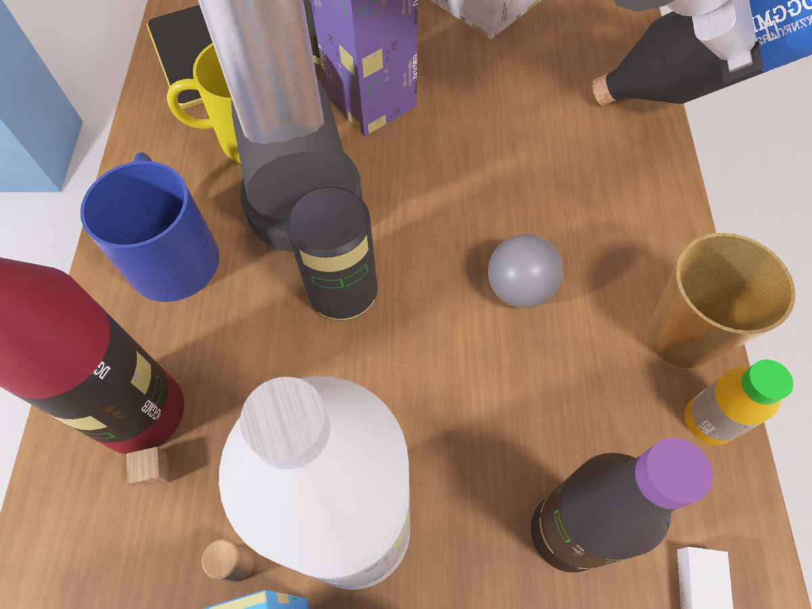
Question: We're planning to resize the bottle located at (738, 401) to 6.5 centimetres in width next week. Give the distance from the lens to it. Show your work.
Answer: Physical size: about 4.4 cm
Opposite edges: (724, 374), (754, 427)
Apparent size = sqrt((754 - 724)^2 + (427 - 374)^2) = 61 px
Focal length: about 630 px
Distance = focal length * physical size / apparent size = 630 * 4.4 / 61 = 45.4 cm
